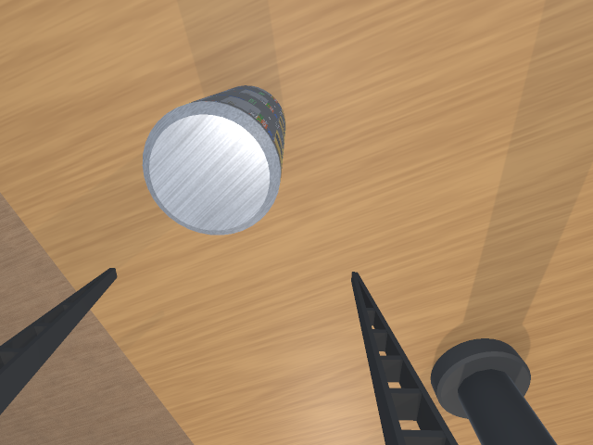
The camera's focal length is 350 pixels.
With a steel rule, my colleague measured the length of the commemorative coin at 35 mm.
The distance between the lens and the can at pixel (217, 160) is 129 mm.
